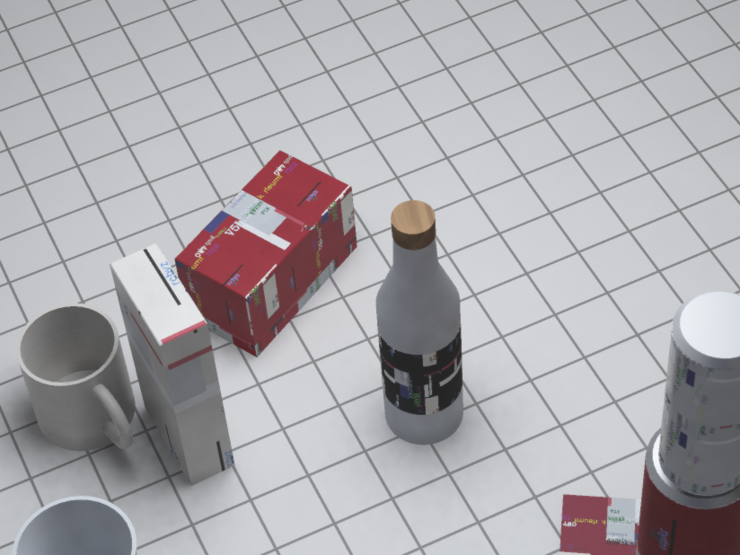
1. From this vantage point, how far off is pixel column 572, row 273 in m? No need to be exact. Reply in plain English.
Roughly 1.6 metres from the viewpoint.
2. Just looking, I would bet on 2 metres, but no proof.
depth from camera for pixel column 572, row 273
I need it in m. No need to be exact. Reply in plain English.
I'd say 1.6 metres.
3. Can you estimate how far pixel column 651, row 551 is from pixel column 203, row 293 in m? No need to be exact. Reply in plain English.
Roughly 0.5 metres in a straight line.
